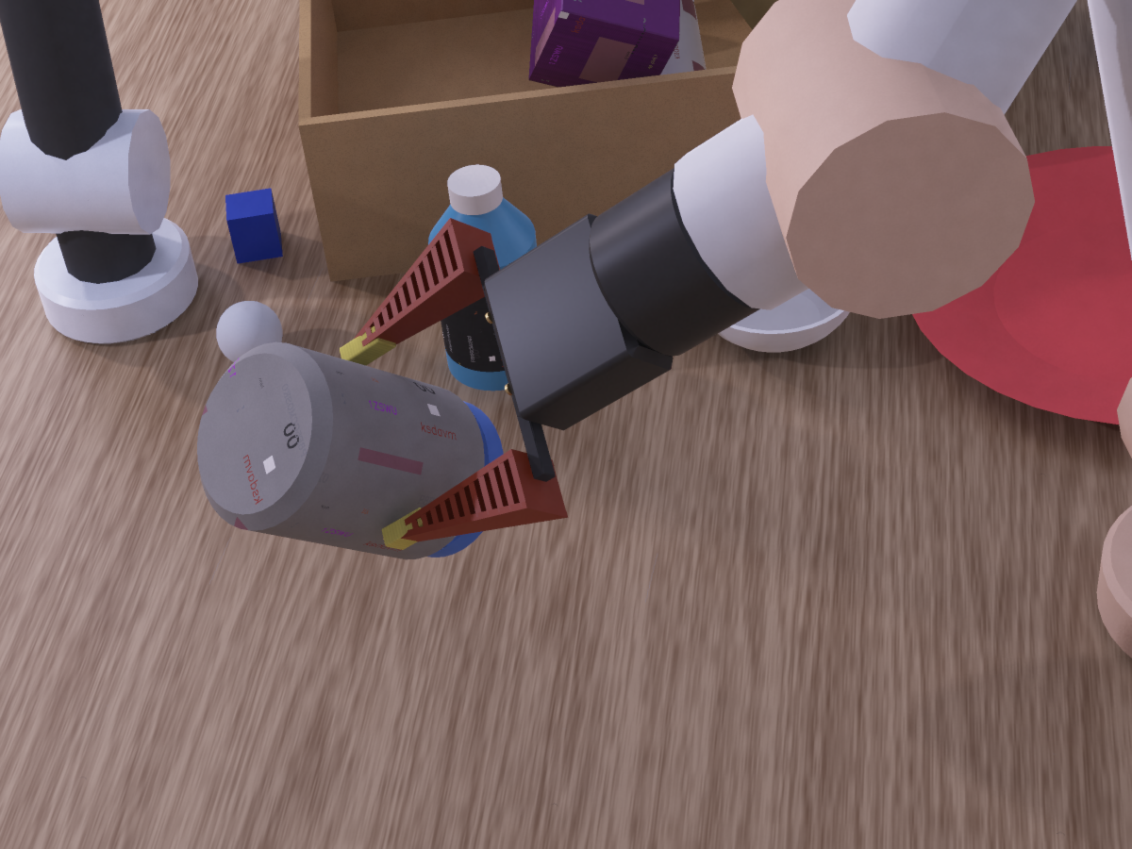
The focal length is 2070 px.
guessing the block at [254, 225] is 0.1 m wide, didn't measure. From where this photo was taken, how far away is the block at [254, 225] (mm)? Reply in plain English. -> The block at [254, 225] has a depth from the camera of 1327 millimeters.
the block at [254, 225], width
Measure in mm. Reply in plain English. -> The width across the block at [254, 225] works out to 31 millimeters.
